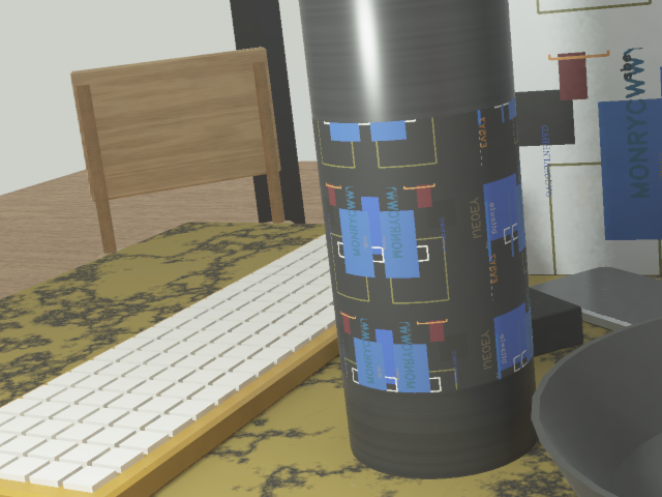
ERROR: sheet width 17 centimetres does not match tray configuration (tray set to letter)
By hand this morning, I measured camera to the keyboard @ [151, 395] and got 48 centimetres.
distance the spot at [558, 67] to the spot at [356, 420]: 27 centimetres
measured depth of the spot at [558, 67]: 60 centimetres
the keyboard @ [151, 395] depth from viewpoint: 48 centimetres
